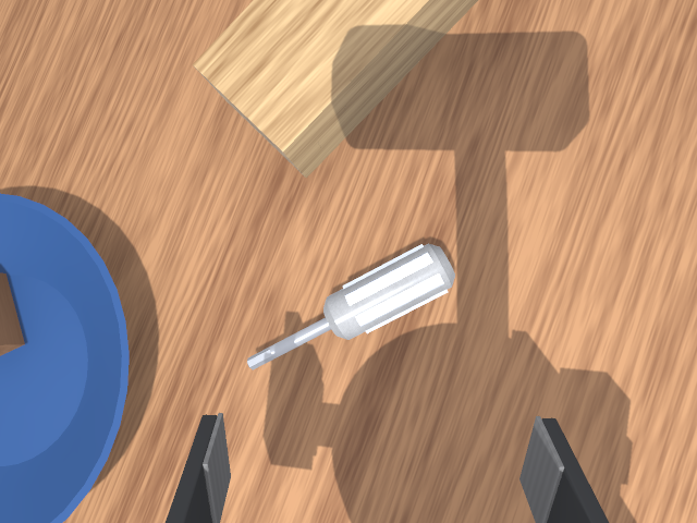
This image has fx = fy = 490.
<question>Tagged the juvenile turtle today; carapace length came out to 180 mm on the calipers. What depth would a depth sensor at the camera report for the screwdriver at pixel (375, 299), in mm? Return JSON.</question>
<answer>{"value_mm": 170}</answer>
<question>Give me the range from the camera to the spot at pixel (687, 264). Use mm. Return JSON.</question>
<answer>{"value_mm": 170}</answer>
